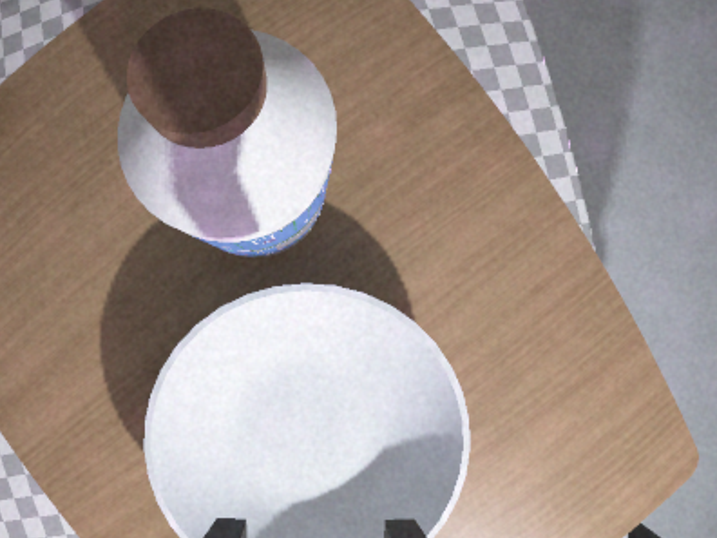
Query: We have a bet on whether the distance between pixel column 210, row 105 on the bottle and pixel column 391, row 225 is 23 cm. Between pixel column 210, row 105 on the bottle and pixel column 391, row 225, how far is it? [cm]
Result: 17 cm
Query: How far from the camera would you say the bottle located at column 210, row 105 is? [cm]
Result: 11 cm
